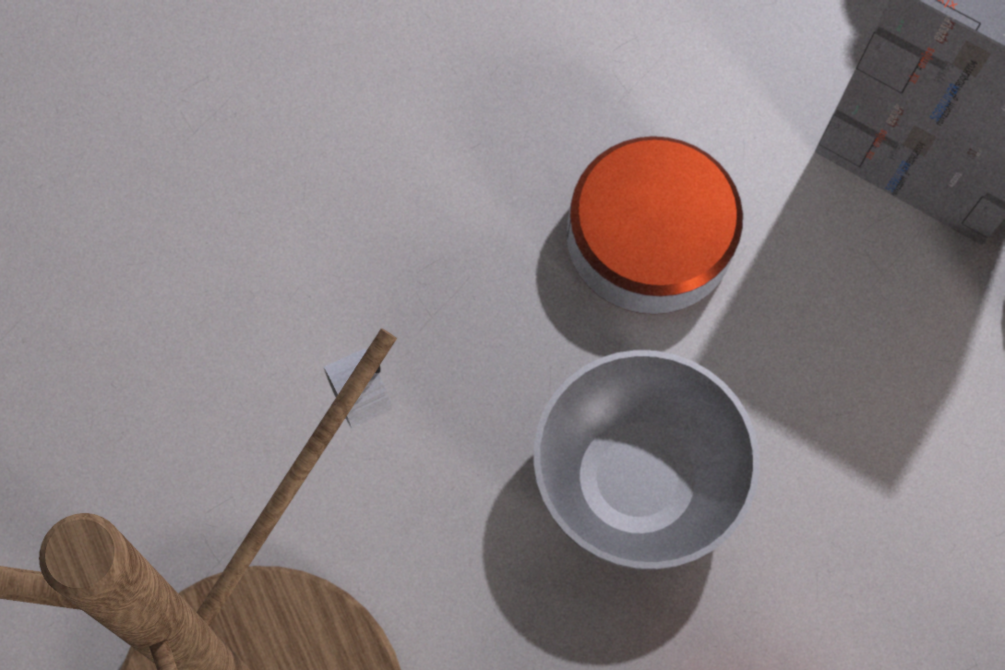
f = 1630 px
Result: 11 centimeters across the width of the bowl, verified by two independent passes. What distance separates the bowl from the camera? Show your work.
Real span = 11.0 cm (given)
Edges: (533, 459), (759, 459)
Span in the image = 759 - 533 = 226 px
Depth = focal length * real span / span in the image = 1630 * 11.0 / 226 = 79.3 cm
